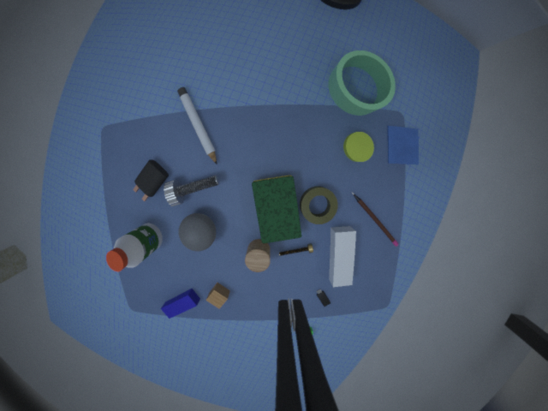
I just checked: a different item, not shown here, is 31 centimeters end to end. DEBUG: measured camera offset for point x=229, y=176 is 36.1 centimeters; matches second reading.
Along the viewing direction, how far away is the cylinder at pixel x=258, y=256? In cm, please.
33.5 centimeters
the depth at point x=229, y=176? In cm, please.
36.1 centimeters
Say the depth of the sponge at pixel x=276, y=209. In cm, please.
34.3 centimeters
